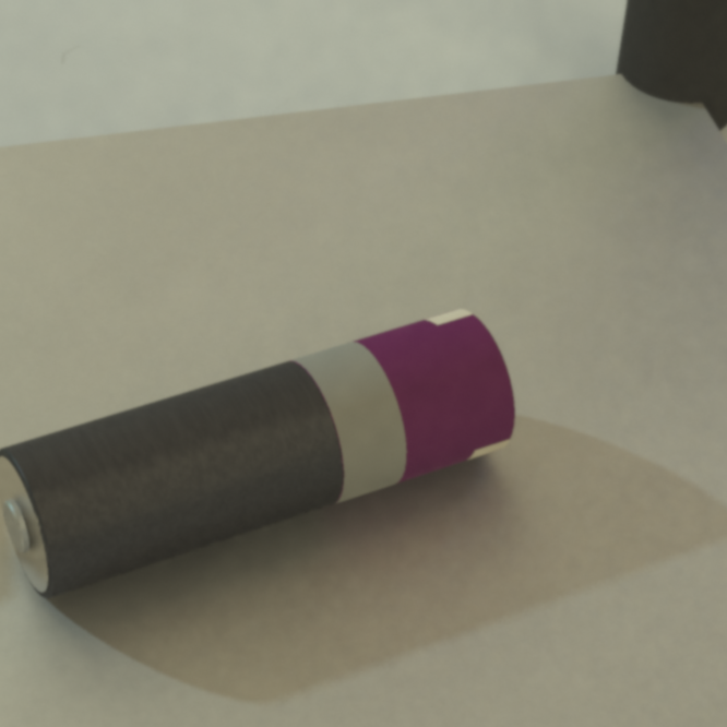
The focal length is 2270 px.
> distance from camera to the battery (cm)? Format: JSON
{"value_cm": 30.2}
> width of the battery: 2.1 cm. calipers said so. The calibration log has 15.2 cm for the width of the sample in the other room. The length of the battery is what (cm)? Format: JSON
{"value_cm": 7.4}
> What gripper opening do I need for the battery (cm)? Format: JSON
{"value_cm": 2.1}
